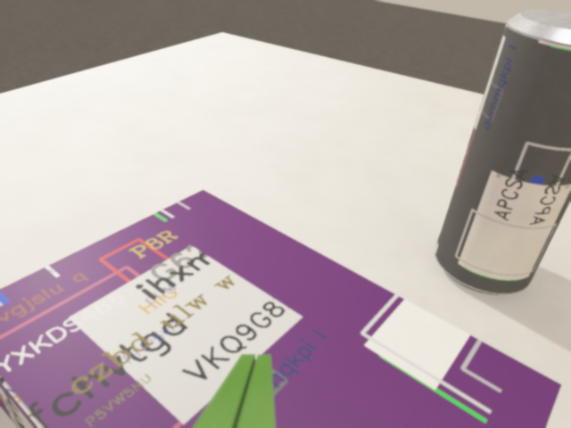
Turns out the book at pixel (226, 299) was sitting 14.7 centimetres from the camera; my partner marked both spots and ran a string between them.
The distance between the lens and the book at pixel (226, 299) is 14.7 centimetres.
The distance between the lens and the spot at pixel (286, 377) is 12.5 centimetres.
